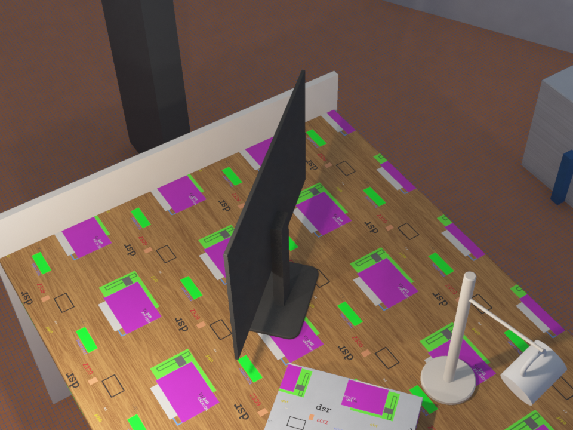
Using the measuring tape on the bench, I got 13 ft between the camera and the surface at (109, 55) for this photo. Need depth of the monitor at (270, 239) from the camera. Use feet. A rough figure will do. 6 ft
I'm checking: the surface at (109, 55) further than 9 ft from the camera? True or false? true
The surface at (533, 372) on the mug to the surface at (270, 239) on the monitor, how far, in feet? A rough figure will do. 2 ft
